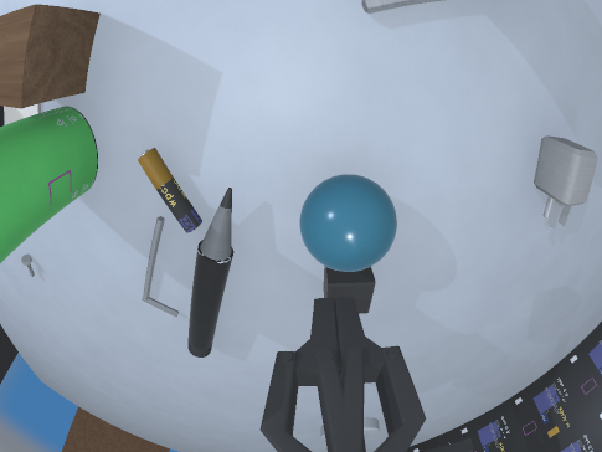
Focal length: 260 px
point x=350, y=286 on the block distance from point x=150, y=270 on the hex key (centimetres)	12
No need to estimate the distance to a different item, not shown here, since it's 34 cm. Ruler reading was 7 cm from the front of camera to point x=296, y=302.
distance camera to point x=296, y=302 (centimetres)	7
